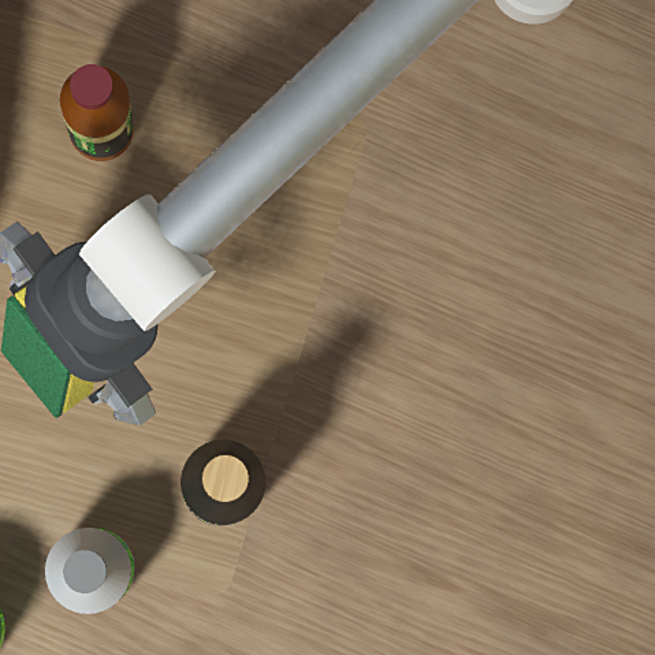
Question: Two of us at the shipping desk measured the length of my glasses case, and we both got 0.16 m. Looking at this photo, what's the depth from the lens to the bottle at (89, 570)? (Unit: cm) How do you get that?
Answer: Physical size ≈ 6.3 cm
Opposite edges: (45, 570), (133, 570)
Size in pixels = 133 - 45 = 88 px
Focal length ≈ 1990 px
Distance = focal length · physical size / size in pixels = 1990 · 6.3 / 88 = 142.5 cm
